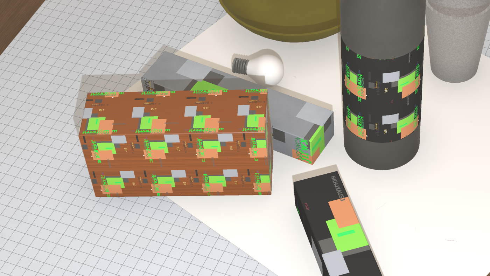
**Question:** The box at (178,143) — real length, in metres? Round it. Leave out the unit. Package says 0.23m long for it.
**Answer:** 0.23

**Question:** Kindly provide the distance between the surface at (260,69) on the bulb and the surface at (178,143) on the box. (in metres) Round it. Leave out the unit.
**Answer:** 0.21

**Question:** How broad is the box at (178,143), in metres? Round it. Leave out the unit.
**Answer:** 0.13

